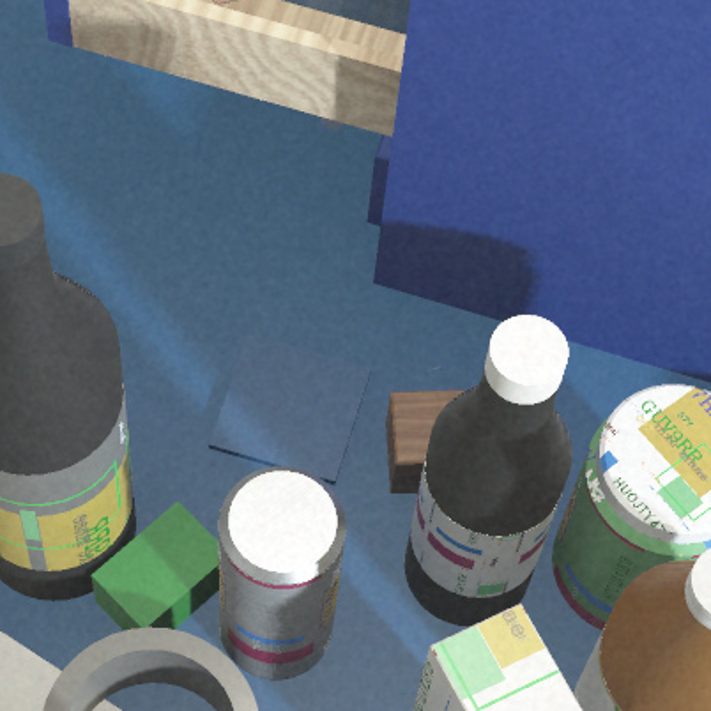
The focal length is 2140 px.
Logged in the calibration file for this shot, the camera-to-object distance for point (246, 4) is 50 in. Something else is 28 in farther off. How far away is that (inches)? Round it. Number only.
78
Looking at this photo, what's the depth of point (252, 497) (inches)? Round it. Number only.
43
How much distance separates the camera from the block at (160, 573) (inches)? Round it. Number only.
47
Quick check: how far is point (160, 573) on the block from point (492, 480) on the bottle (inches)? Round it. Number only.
9
